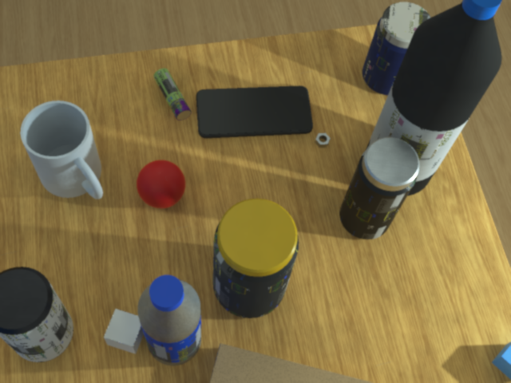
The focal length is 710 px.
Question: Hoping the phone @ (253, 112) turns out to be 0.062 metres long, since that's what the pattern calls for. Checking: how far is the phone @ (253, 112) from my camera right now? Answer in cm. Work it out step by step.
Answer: Real size ≈ 14.4 cm
Opposite edges: (197, 114), (310, 109)
Size in the image = √((310 - 197)² + (114 - 109)²) = 113 px
Depth = focal length · real size / size in the image = 710 · 14.4 / 113 = 90.5 cm
